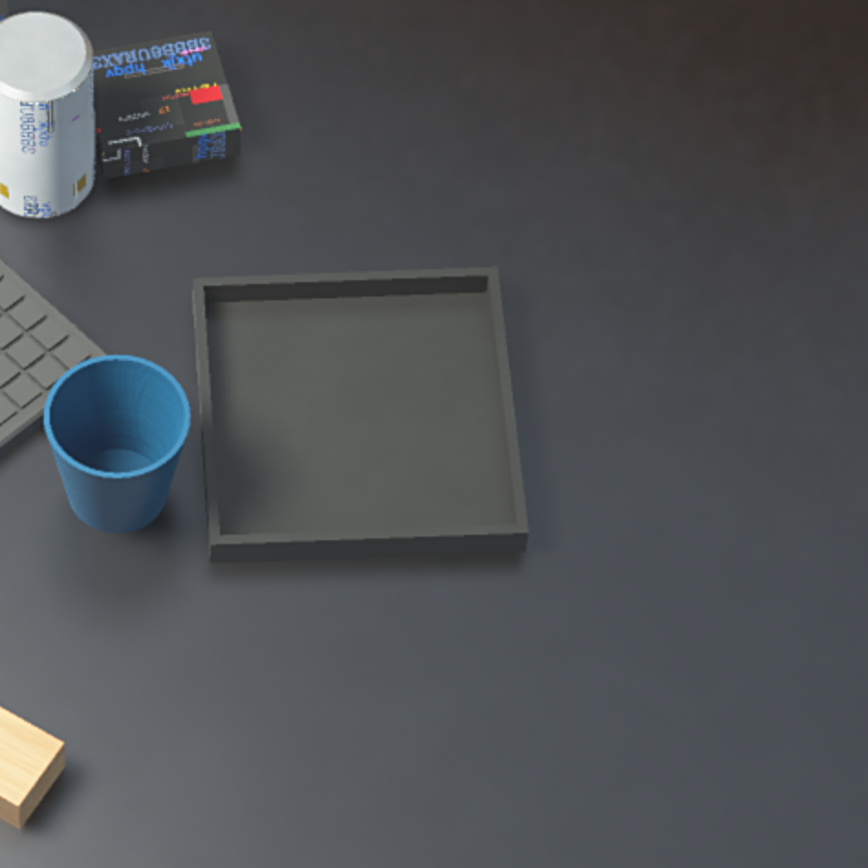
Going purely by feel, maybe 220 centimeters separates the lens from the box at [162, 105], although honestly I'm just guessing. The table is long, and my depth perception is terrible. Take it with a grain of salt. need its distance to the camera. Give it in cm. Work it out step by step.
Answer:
True size: about 8.3 cm
Endpoints: (95, 115), (230, 91)
Size in pixels = sqrt((230 - 95)^2 + (115 - 91)^2) = 137 px
Focal length: about 4080 px
Depth = focal length * true size / size in pixels = 4080 * 8.3 / 137 = 247.2 cm
